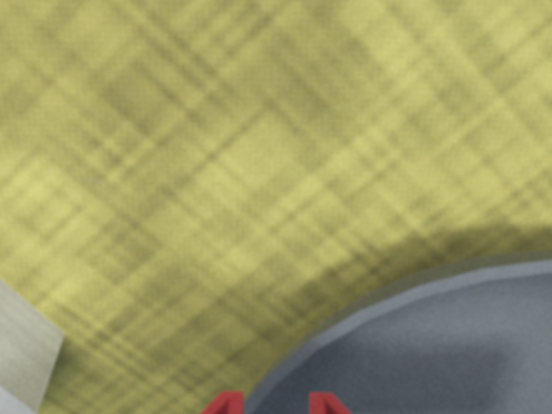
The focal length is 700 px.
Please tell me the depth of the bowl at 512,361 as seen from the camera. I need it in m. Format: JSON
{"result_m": 0.188}
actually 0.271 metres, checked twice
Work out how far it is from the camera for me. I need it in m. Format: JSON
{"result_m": 0.271}
